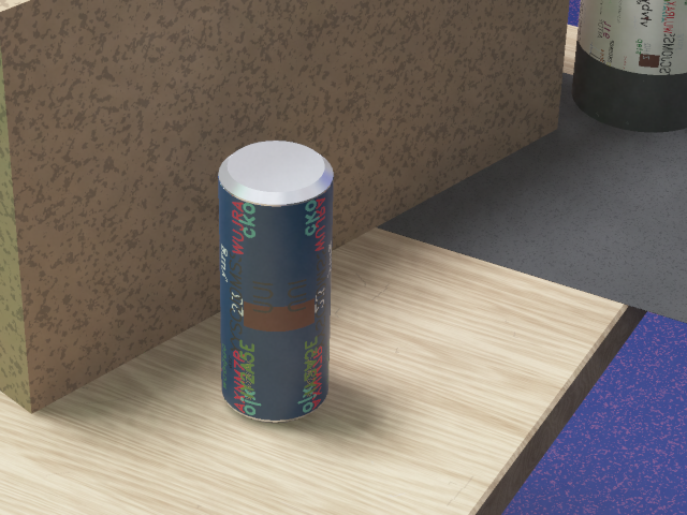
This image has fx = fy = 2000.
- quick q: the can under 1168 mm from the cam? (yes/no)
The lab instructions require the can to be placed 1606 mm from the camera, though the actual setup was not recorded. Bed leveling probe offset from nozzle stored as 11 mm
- yes
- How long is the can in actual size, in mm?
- approx. 139 mm
